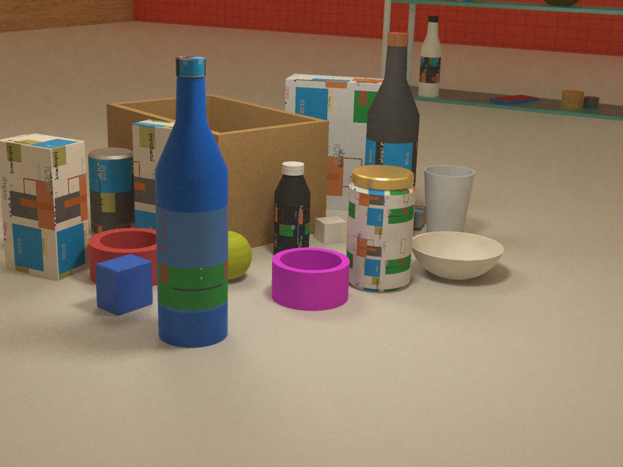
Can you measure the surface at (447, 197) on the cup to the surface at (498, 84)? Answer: Approximately 1.856 meters.
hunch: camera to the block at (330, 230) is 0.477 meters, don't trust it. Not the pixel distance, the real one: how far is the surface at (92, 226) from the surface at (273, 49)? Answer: The distance is about 2.714 meters.
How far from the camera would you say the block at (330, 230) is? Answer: Estimated at 1.312 meters.
